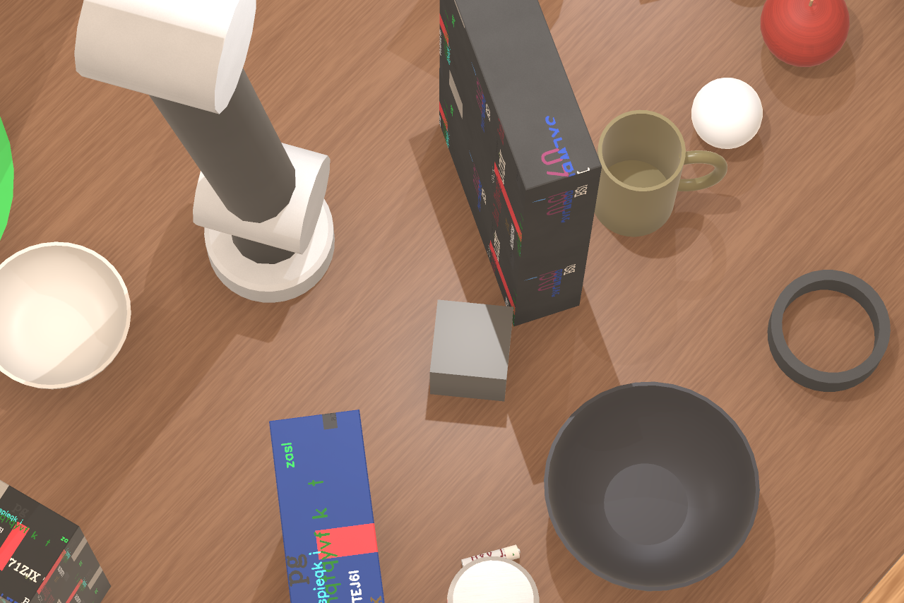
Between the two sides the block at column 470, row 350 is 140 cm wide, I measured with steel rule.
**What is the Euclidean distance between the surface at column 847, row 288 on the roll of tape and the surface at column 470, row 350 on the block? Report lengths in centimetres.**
31 cm

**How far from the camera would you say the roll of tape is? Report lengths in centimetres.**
209 cm

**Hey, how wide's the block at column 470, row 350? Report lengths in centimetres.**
140 cm can't be right. It looks like about 6 cm.

